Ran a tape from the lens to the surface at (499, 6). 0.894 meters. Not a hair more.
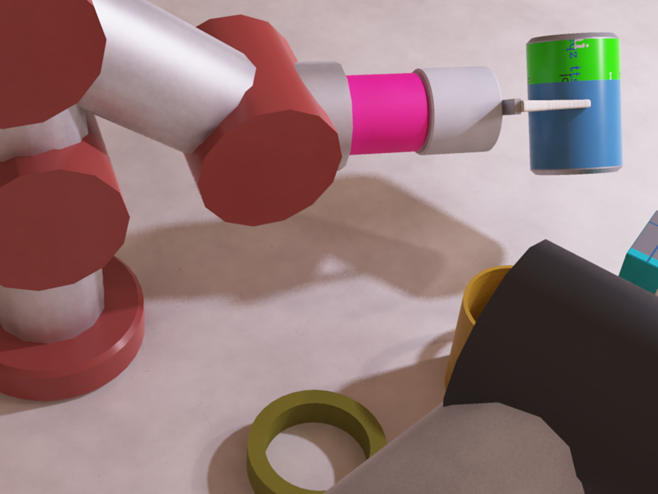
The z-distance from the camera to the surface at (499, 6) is 0.894 meters.
